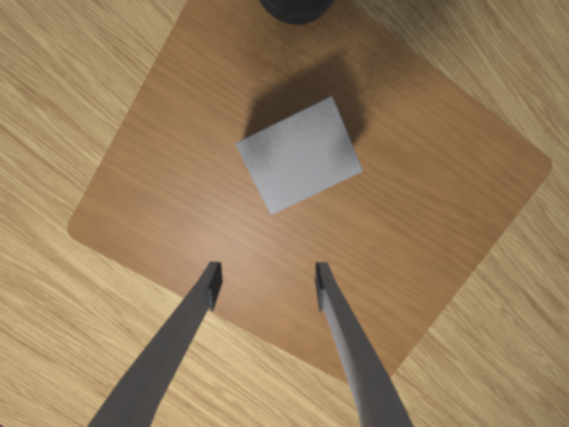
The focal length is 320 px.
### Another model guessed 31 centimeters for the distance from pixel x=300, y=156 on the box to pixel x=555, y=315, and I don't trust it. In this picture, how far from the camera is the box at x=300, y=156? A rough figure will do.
28 centimeters

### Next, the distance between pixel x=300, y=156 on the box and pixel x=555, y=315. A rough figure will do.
43 centimeters

